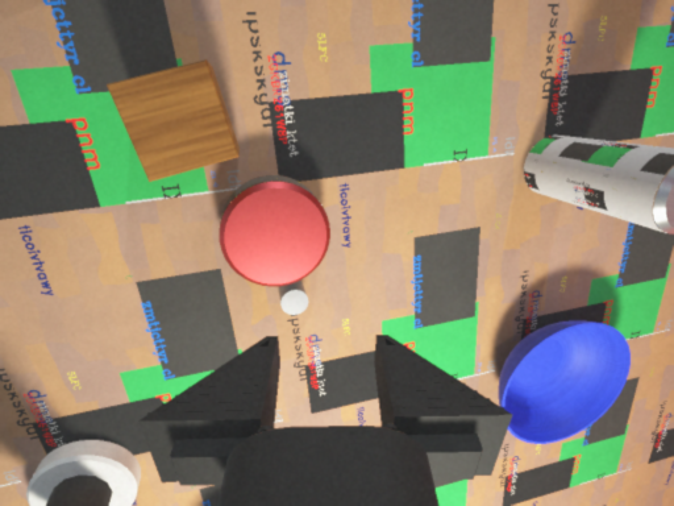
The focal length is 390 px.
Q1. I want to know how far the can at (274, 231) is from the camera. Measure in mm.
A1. approx. 297 mm

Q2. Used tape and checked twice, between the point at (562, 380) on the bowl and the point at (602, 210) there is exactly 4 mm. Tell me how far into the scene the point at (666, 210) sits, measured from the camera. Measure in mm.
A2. approx. 246 mm

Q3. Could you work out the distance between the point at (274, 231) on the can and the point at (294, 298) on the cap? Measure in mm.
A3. approx. 65 mm

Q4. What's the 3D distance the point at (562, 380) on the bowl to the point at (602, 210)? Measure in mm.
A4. Roughly 262 mm. The 4 mm figure must have the wrong number or unit.

